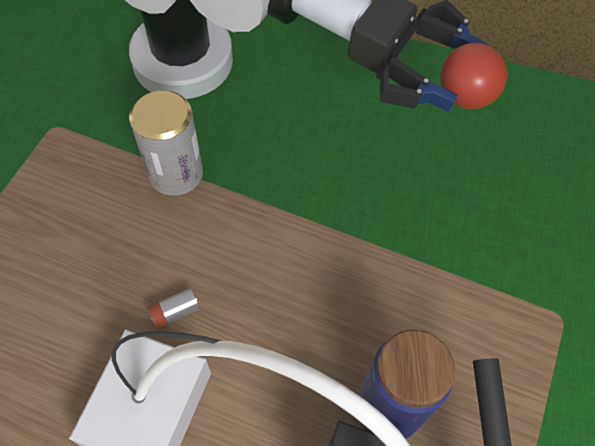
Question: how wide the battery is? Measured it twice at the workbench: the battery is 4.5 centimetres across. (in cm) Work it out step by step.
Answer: Real size = 4.5 cm, as given
There's nothing to calculate: the width is 4.5 cm.
